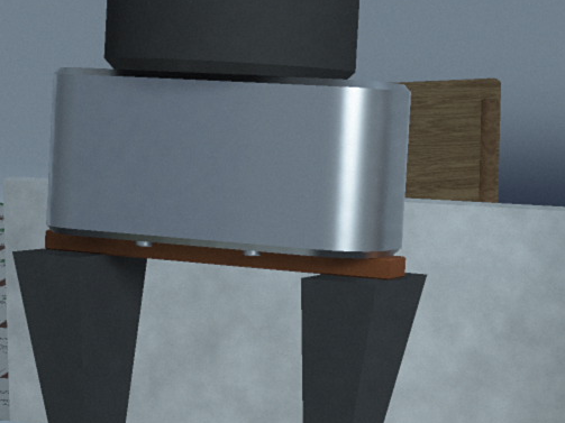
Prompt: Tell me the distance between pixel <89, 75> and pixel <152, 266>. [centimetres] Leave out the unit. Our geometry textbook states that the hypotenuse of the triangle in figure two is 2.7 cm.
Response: 118.2

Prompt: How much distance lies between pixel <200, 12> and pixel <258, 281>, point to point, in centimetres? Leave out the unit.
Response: 118.5

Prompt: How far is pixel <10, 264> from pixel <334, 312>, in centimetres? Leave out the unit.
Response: 127.7

